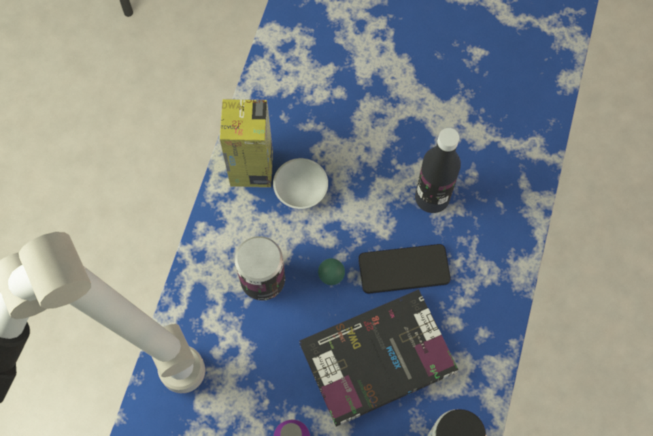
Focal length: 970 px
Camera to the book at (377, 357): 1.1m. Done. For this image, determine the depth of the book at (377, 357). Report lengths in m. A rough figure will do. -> 1.1m
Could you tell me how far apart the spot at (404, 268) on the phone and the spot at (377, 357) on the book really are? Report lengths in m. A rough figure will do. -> about 0.11m
